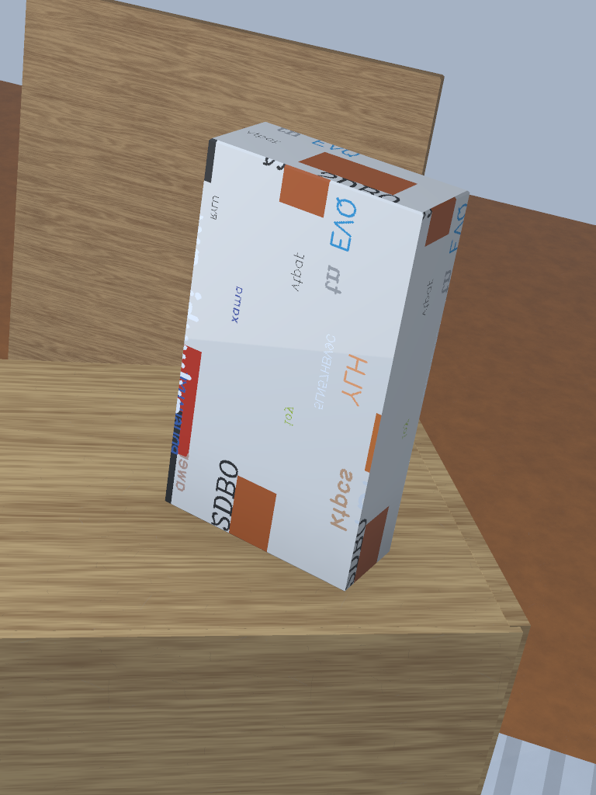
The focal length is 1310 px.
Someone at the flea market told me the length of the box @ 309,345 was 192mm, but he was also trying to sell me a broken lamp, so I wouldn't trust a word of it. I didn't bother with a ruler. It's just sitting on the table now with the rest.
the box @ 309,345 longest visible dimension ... 164mm
